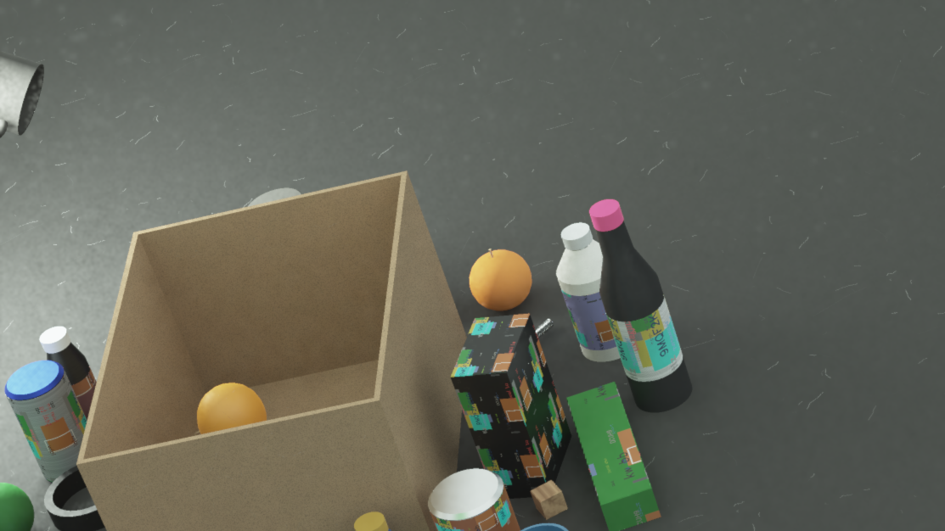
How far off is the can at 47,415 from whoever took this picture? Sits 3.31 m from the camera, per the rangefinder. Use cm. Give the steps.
Distance = 331.0 cm (your figure)
Answer: 331.0 cm
